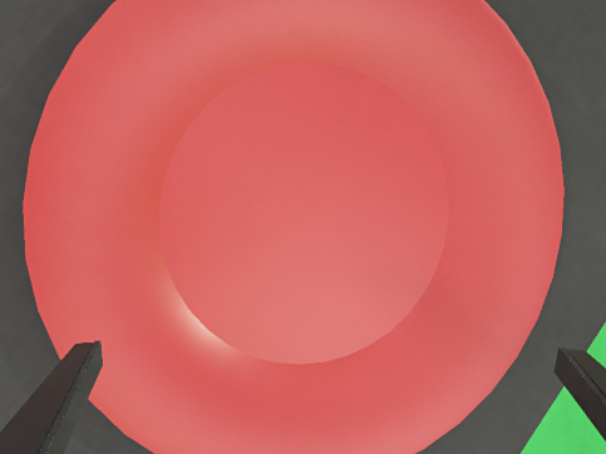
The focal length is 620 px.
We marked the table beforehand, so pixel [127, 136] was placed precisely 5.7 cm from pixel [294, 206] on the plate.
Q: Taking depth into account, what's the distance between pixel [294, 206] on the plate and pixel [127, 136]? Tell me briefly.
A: Straight line: 5.7 cm.
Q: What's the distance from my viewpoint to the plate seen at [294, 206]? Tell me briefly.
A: 20.1 cm from the camera.
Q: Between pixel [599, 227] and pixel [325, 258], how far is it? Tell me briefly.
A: 11.1 cm
